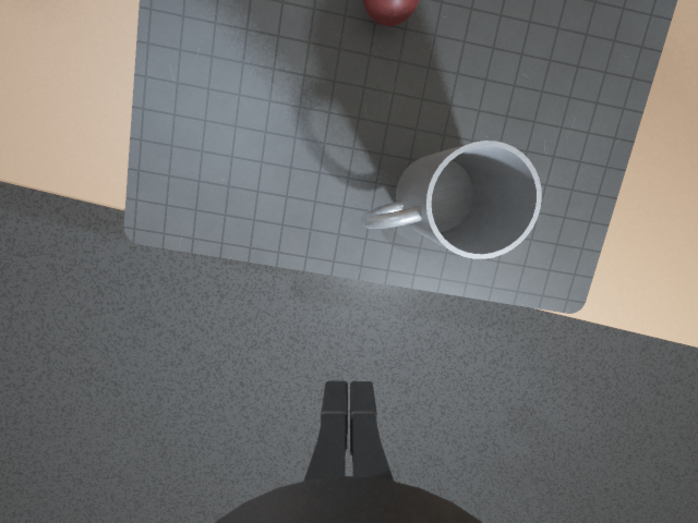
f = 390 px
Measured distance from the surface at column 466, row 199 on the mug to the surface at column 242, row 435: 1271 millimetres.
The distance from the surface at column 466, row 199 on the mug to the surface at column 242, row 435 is 1271 millimetres.
